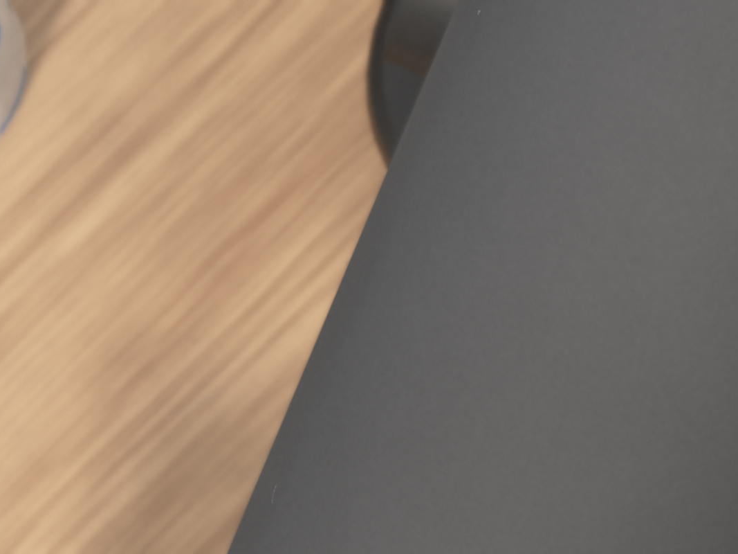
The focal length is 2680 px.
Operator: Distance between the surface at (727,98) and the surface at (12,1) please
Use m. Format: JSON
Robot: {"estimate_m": 0.587}
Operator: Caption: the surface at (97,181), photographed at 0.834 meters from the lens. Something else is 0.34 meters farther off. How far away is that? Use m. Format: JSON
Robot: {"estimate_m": 1.174}
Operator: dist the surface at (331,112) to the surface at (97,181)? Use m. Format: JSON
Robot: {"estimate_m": 0.076}
